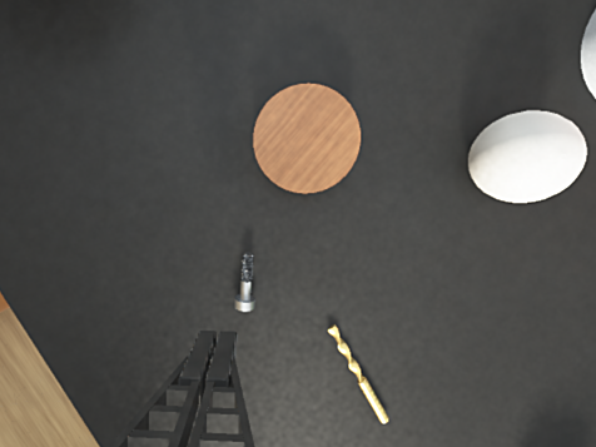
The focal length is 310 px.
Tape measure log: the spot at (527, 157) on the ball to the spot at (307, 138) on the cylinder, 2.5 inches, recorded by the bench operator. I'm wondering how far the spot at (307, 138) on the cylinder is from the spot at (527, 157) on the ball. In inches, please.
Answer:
2.5 inches
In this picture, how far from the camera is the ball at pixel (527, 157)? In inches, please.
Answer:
3.9 inches
